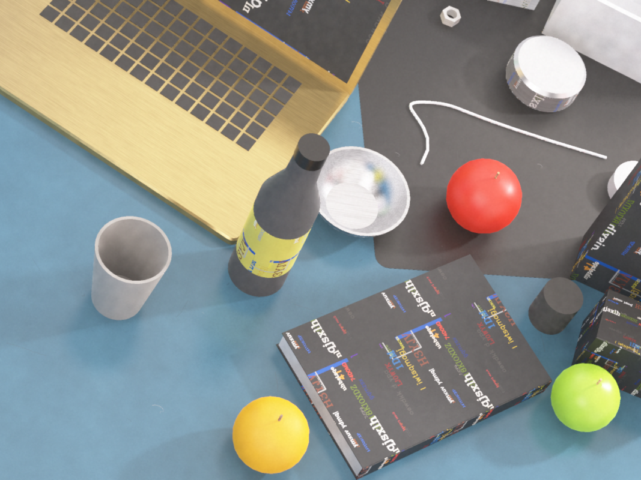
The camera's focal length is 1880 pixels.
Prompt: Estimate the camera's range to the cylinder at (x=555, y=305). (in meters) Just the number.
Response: 1.91

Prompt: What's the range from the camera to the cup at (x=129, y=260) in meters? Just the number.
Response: 1.82

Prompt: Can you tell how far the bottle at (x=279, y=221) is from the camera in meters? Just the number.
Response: 1.76

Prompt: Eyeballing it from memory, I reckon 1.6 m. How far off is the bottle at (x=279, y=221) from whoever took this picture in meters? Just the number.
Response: 1.76

